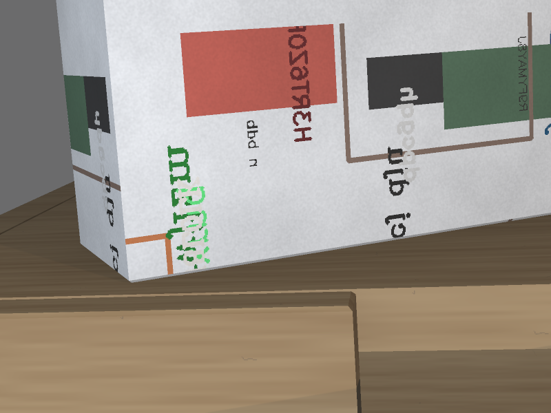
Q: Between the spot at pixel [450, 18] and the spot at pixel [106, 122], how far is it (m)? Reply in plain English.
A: The segment joining the spot at pixel [106, 122] and the spot at pixel [450, 18] has a length of 0.102 m.
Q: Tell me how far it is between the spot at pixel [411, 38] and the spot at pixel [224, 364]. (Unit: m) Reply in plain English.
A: The direct distance between the spot at pixel [411, 38] and the spot at pixel [224, 364] works out to 0.109 m.
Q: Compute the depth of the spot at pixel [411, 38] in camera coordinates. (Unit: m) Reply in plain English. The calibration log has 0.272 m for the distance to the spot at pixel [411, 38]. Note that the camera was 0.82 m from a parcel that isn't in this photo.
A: Measured from the camera, the spot at pixel [411, 38] is 0.272 m away.
